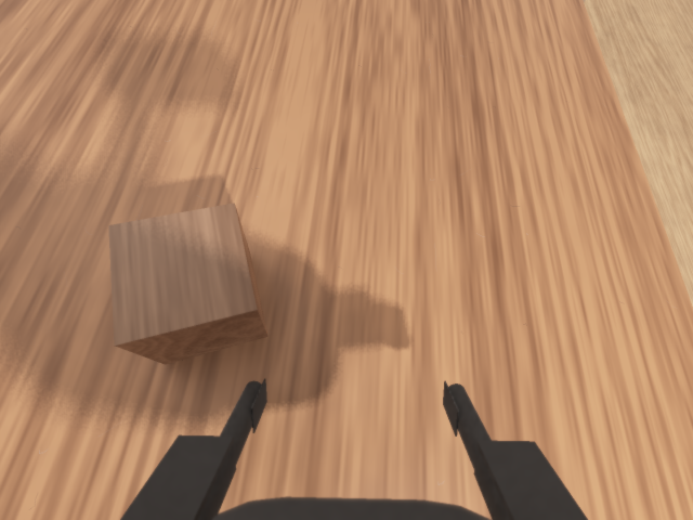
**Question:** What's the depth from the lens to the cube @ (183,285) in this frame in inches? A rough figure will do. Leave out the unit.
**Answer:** 5

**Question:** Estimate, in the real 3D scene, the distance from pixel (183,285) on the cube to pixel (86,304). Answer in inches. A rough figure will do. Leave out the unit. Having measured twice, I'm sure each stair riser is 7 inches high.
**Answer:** 3

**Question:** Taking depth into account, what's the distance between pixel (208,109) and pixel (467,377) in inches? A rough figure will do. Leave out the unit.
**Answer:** 9

